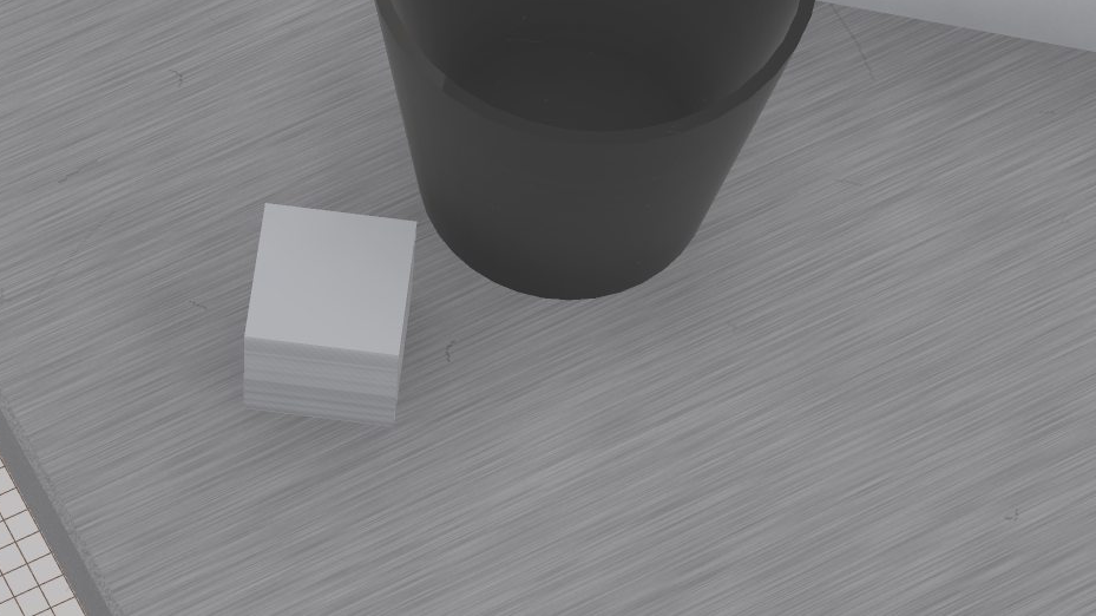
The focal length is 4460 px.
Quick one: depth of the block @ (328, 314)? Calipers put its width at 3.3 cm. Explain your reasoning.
Physical size ~ 3.3 cm, as given
Edges: (249, 304), (406, 324)
Apparent size = sqrt((406 - 249)**2 + (324 - 304)**2) = 158 px
Depth = focal length * physical size / apparent size = 4460 * 3.3 / 158 = 93.2 cm
